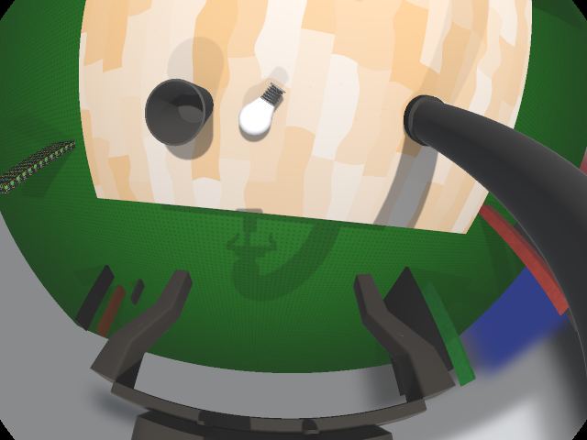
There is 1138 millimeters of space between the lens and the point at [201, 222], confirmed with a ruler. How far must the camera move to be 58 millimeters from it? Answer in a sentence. That would be 1080 millimeters.
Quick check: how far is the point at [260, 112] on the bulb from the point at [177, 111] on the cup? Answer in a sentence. Going straight from the point at [260, 112] on the bulb to the point at [177, 111] on the cup covers 107 millimeters.
